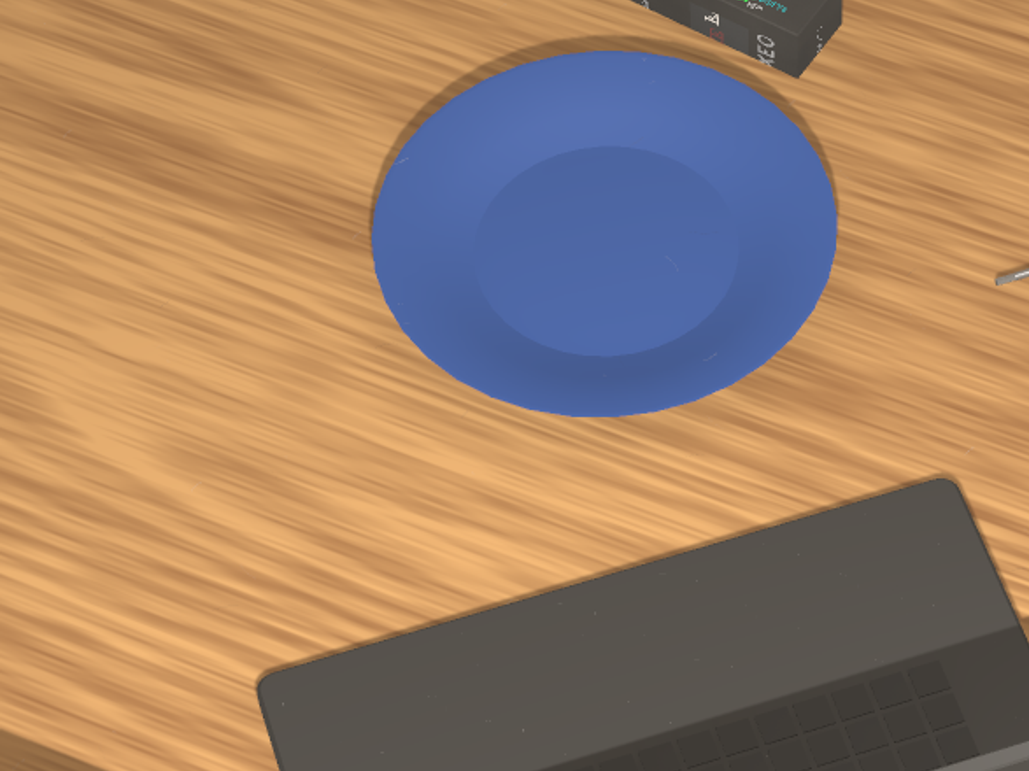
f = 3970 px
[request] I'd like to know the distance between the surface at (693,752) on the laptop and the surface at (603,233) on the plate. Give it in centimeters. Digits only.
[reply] 32
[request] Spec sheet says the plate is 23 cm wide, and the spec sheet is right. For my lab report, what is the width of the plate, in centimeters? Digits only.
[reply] 23
